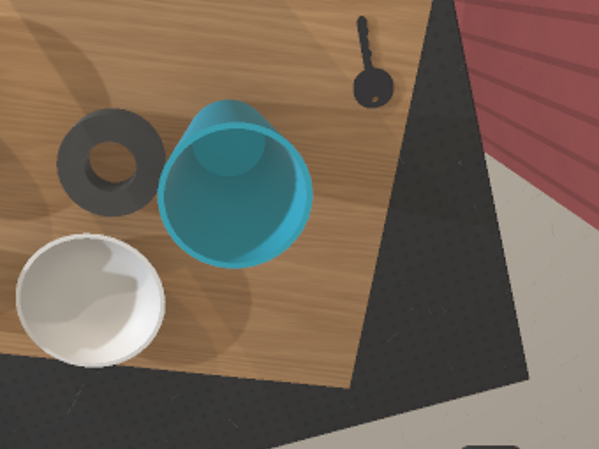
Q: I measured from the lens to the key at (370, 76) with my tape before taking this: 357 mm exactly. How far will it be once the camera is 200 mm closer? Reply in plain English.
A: It works out to 157 mm.
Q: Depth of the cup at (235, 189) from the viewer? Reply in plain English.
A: The cup at (235, 189) sits 351 mm from the camera.
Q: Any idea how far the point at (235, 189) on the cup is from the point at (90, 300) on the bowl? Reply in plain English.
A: Going straight from the point at (235, 189) on the cup to the point at (90, 300) on the bowl covers 111 mm.
